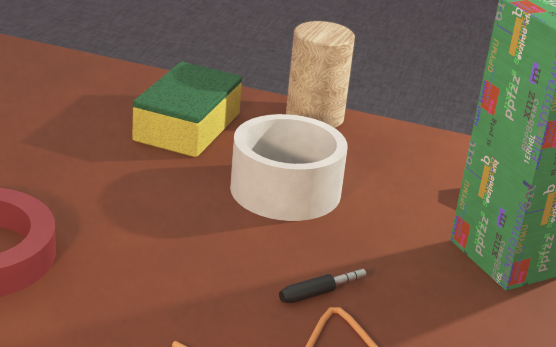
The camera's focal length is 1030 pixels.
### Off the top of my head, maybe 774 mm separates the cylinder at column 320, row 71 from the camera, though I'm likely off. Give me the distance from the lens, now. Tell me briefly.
It's roughly 937 mm from the lens.

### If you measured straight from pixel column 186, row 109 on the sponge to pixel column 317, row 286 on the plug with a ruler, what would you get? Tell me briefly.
roughly 234 mm

